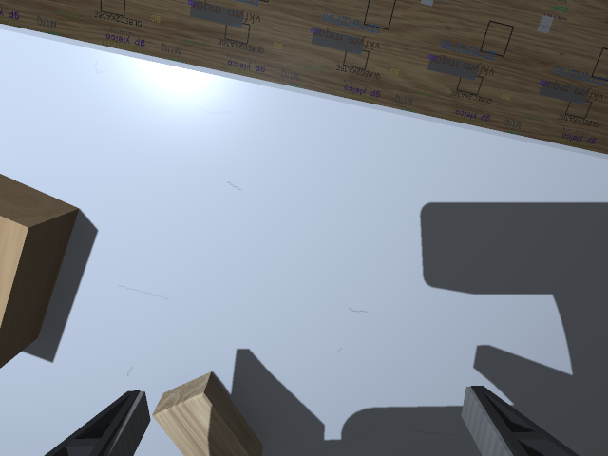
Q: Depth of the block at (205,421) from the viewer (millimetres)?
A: 155 mm
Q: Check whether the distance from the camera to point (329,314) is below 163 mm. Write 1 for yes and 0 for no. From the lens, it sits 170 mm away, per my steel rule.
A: 0
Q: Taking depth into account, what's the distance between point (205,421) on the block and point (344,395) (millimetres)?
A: 71 mm
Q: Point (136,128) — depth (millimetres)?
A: 144 mm
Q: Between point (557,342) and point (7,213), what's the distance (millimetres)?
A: 251 mm
